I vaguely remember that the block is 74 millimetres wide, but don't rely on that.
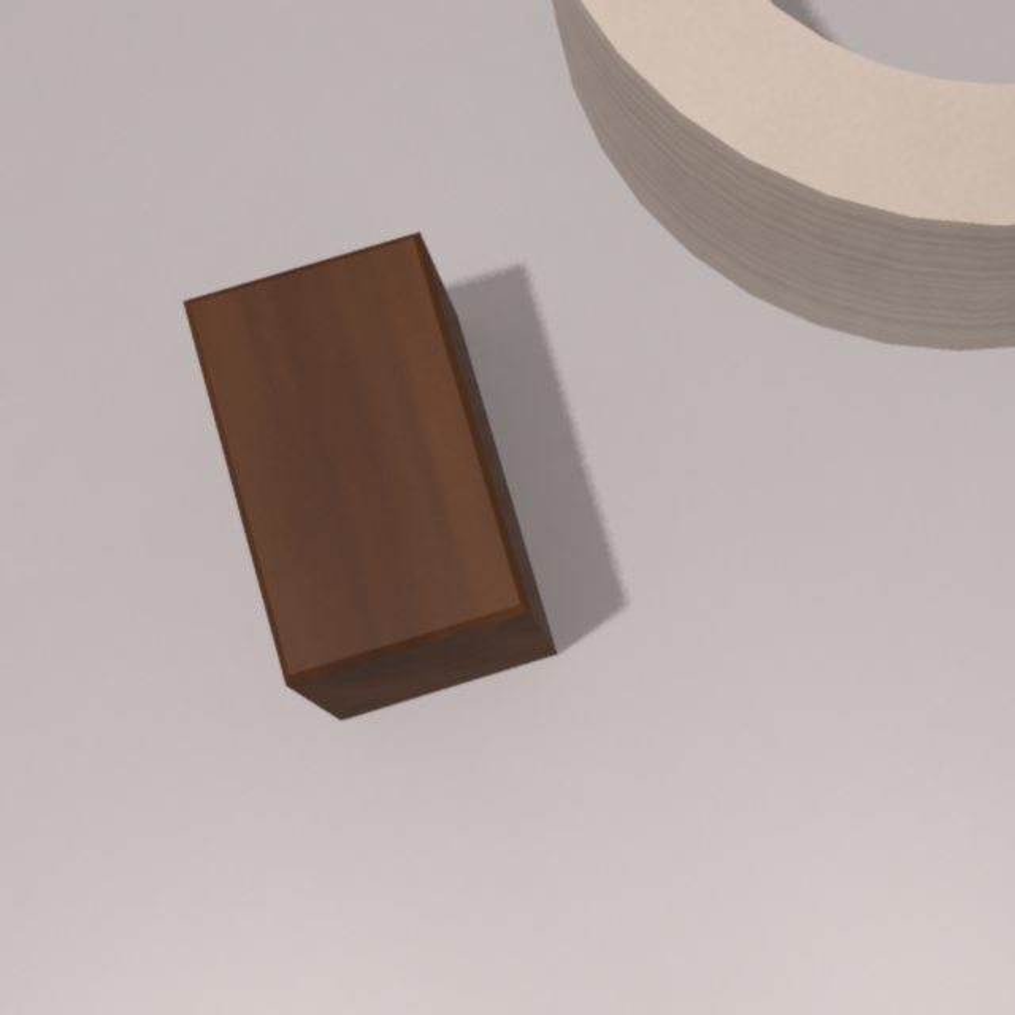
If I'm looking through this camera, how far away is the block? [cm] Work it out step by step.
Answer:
Physical span ≈ 2.9 cm
Edge pixels: (241, 517), (493, 442)
Span in the image = √((493 - 241)² + (517 - 442)²) = 263 px
Focal length ≈ 2200 px
Depth = focal length · physical span / span in the image = 2200 · 2.9 / 263 = 24.3 cm
